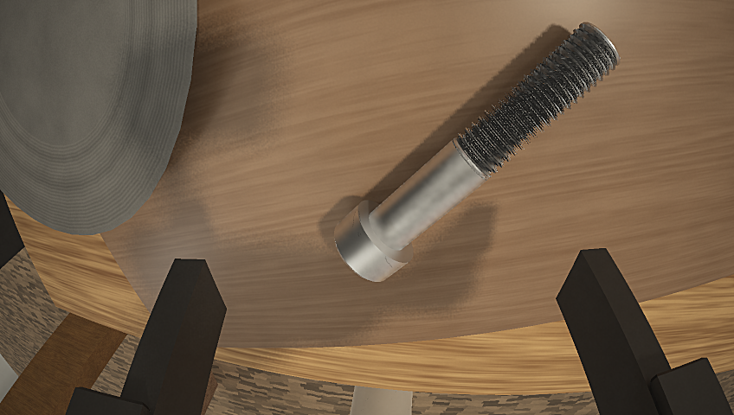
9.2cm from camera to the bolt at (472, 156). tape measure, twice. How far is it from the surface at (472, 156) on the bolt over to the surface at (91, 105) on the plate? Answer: It comes to 13.5cm.
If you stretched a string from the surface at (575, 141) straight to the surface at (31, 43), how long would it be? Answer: It comes to 20.9cm.
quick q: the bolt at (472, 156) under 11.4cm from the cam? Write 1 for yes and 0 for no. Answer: 1
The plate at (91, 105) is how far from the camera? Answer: 10.9cm.
